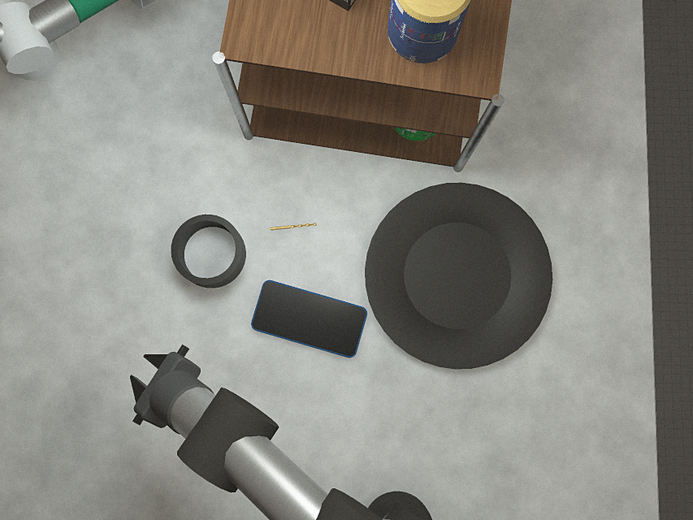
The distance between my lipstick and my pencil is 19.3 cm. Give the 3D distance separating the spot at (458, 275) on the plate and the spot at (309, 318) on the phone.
Taking depth into account, the spot at (458, 275) on the plate and the spot at (309, 318) on the phone are 21.1 cm apart.

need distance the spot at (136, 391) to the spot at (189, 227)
The straight-line distance between the spot at (136, 391) and the spot at (189, 227) is 25.5 cm.

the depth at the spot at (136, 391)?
The distance from the camera to the spot at (136, 391) is 91.9 cm.

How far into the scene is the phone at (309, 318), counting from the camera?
The range from the camera to the phone at (309, 318) is 111.1 cm.

